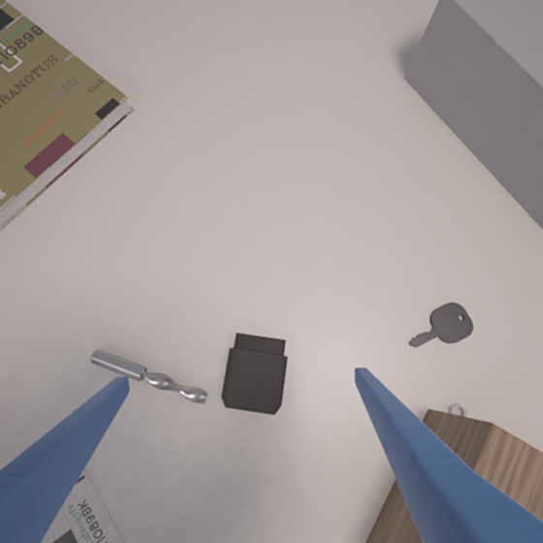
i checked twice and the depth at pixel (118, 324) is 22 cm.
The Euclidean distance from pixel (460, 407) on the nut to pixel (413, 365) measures 3.2 cm.
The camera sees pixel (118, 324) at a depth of 22 cm.
